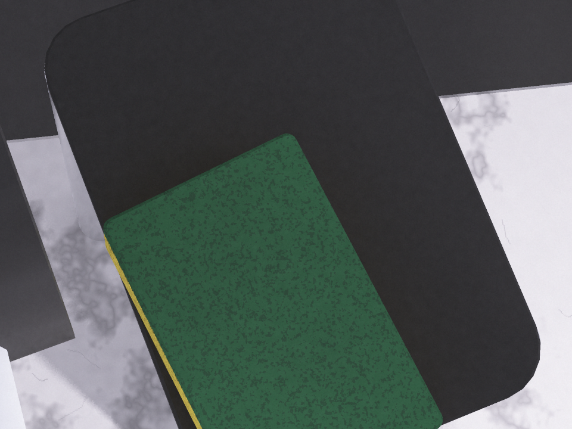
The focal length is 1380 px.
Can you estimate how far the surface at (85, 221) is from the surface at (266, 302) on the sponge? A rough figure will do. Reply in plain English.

Looks like 0.28 m.

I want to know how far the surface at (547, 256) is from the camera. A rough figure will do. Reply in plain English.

Estimated at 0.75 m.

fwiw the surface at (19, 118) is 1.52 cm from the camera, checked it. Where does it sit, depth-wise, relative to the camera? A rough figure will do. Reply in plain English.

That 1.52 cm doesn't fit this picture. I'd estimate 1.52 m.

